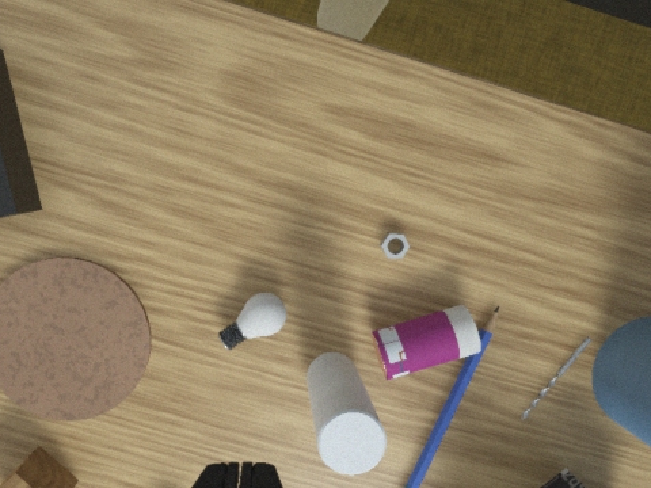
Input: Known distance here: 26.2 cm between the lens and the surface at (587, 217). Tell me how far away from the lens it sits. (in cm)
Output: 26.2
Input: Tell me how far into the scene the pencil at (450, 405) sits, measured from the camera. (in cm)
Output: 26.1
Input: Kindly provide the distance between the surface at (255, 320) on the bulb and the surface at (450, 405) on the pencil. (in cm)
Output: 9.8
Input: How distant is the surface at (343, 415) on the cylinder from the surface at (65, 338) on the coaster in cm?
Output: 13.2
